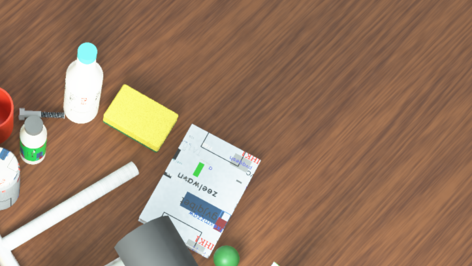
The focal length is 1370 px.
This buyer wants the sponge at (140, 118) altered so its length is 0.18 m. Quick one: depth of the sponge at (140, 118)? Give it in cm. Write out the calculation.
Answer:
Physical size ≈ 10.9 cm
Opposite edges: (112, 102), (168, 134)
Apparent size = sqrt((168 - 112)^2 + (134 - 102)^2) = 64 px
Depth = focal length * physical size / apparent size = 1370 * 10.9 / 64 = 233.3 cm
